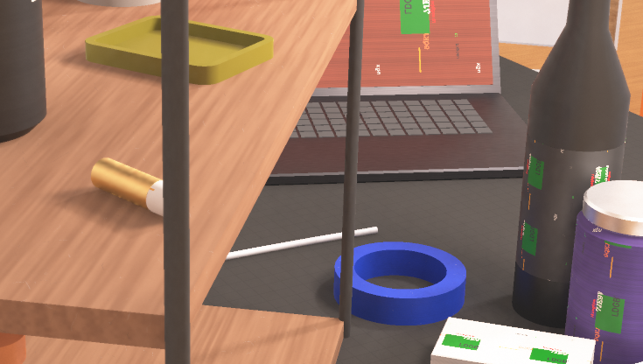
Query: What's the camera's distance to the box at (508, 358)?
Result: Around 101.5 cm.
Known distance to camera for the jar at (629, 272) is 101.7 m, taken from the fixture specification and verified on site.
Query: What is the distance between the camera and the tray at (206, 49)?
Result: Around 83.6 cm.
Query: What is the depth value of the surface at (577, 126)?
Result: Around 105.7 cm.
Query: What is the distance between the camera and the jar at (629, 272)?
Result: I think there's been a mix-up: it looks like 101.7 cm, not 101.7 m.
